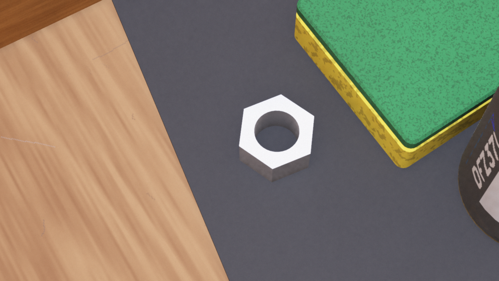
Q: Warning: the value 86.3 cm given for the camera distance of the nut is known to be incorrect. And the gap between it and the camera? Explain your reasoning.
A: Actual size ≈ 2.6 cm
Opposite edges: (240, 134), (311, 142)
Size in pixels = √((311 − 240)² + (142 − 134)²) = 71 px
Focal length ≈ 940 px
Distance from the camera = focal length × actual size ÷ size in pixels = 940 × 2.6 ÷ 71 = 34.4 cm
